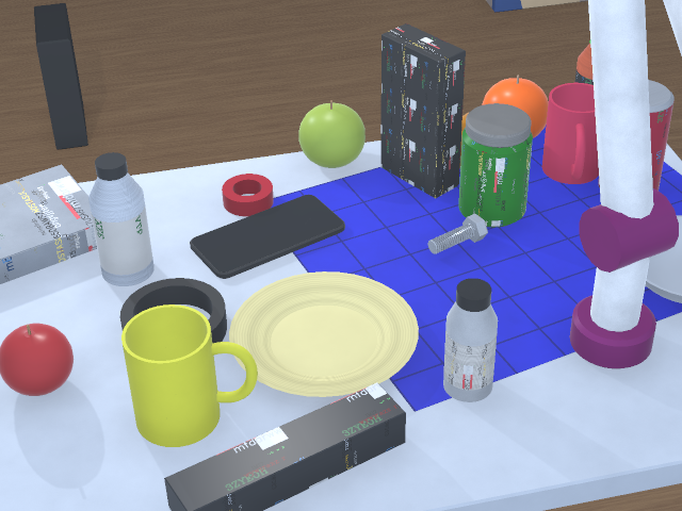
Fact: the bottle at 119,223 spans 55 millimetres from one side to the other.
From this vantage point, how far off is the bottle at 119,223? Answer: ~1218 millimetres
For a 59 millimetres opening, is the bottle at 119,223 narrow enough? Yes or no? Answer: yes
